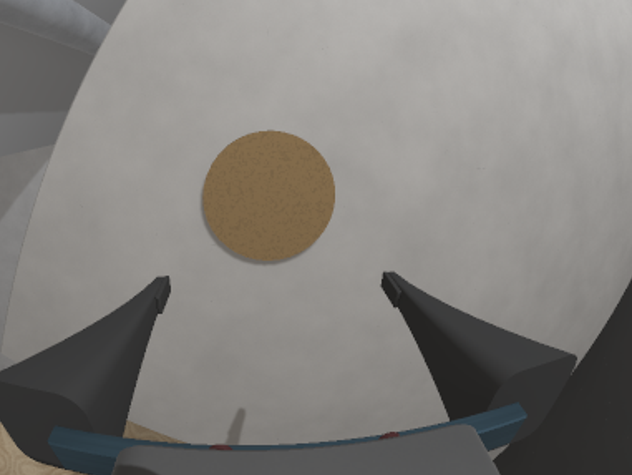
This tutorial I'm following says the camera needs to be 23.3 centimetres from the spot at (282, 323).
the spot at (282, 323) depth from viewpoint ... 29.3 centimetres
